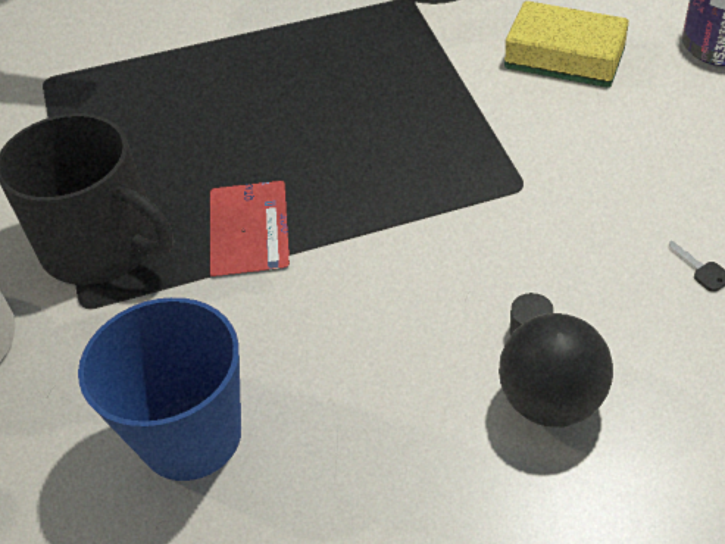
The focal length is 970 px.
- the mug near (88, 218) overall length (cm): 11.4
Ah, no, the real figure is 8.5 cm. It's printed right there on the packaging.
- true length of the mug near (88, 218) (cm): 8.5
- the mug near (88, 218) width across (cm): 6
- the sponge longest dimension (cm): 7
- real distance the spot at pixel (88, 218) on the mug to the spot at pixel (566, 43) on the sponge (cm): 29.3
